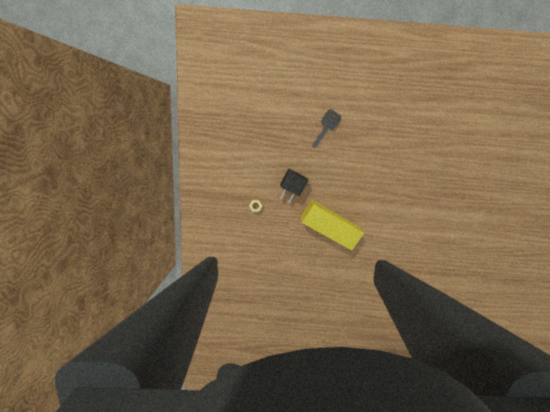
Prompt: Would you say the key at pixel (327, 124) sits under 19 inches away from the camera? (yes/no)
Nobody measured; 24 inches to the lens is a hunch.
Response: Yes

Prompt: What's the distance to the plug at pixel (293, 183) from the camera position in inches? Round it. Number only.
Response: 14

